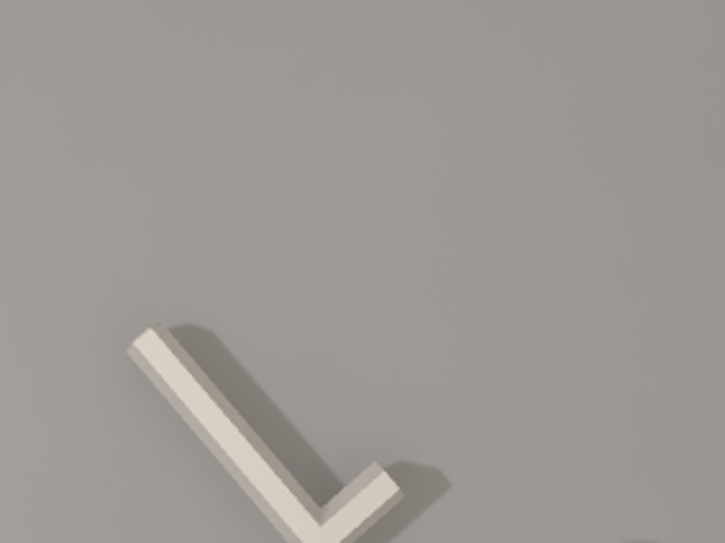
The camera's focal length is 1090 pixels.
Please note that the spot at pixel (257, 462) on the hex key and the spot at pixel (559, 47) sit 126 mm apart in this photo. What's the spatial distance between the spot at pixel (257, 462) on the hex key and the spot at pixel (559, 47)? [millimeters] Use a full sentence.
From the spot at pixel (257, 462) on the hex key to the spot at pixel (559, 47) it is 126 mm.
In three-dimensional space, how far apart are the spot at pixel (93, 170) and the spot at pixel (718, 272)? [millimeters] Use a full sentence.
The 3D distance between the spot at pixel (93, 170) and the spot at pixel (718, 272) comes to 153 mm.
